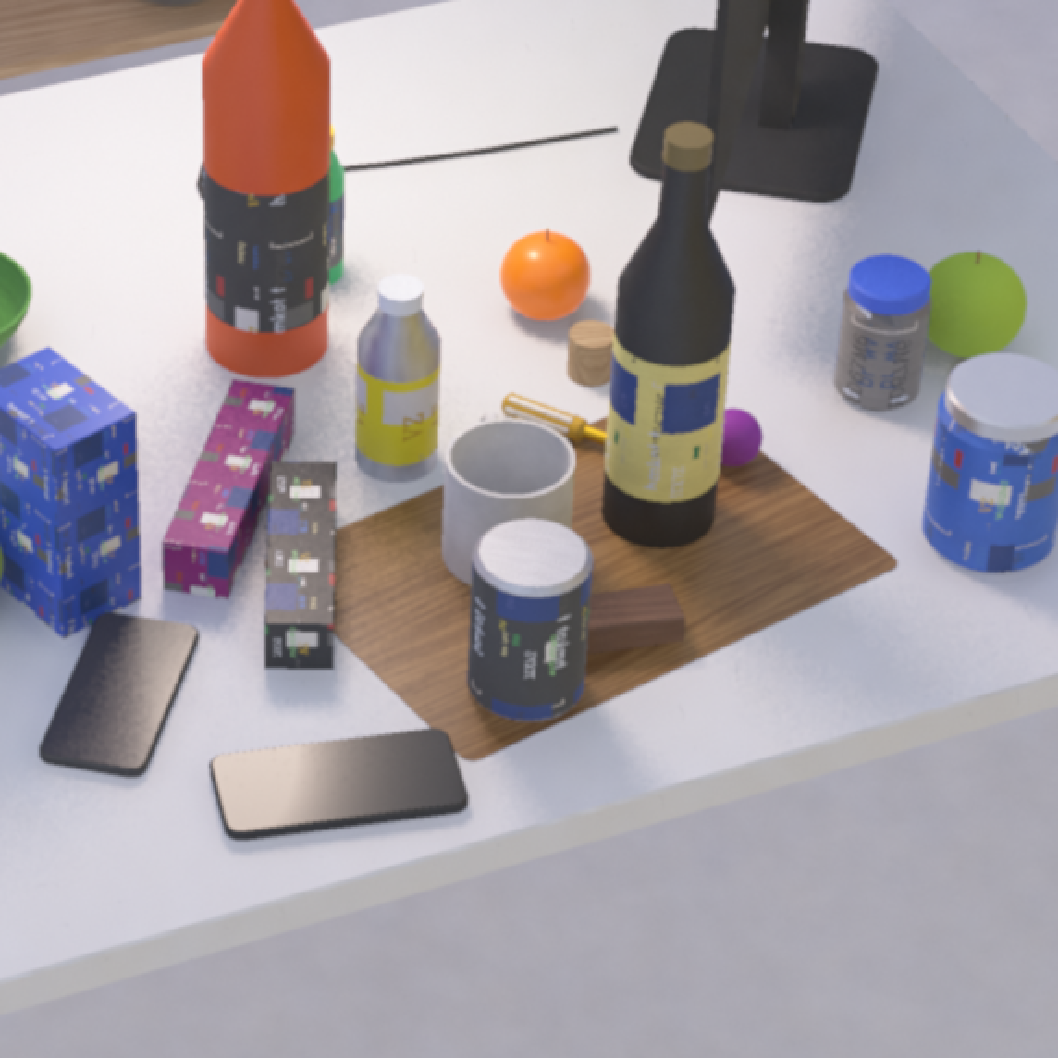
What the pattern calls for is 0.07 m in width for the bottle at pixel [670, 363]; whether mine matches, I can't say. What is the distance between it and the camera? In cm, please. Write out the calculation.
Real size ~ 7.3 cm
Edge pixels: (615, 330), (729, 340)
Apparent size = sqrt((729 - 615)**2 + (340 - 330)**2) = 114 px
Focal length ~ 3640 px
Depth = focal length * real size / apparent size = 3640 * 7.3 / 114 = 233.1 cm
